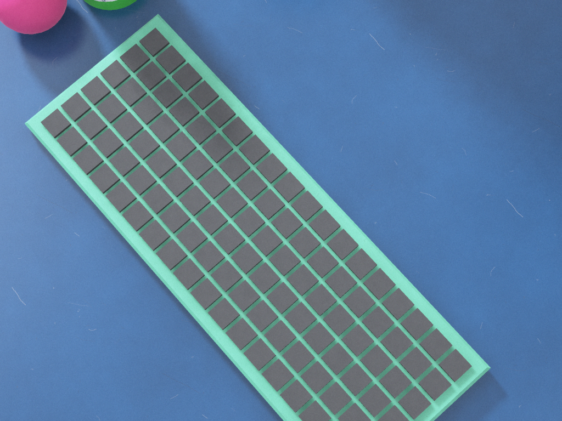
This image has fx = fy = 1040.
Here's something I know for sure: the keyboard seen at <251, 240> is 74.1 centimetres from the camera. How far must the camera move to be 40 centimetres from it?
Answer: Going by the figure you gave, it's 34.1 centimetres.
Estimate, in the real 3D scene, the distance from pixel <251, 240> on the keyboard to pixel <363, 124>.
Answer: I get 12.3 centimetres.
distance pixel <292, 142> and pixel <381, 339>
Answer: 16.1 centimetres
